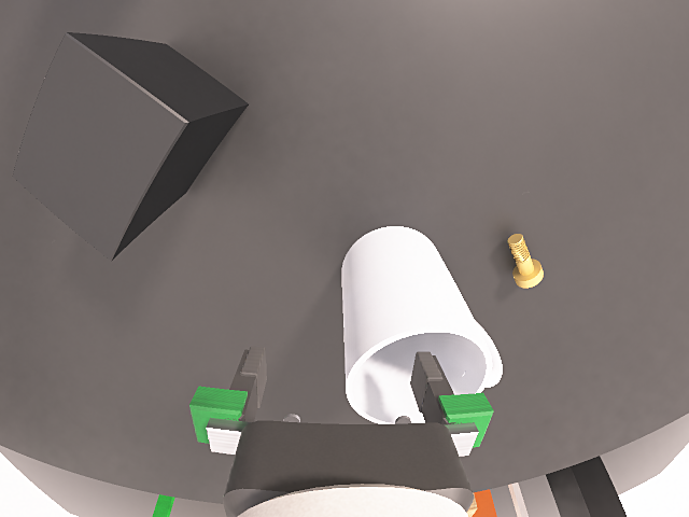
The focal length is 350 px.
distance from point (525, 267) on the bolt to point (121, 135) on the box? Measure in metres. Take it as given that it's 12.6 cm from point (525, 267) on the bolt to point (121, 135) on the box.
0.126 m

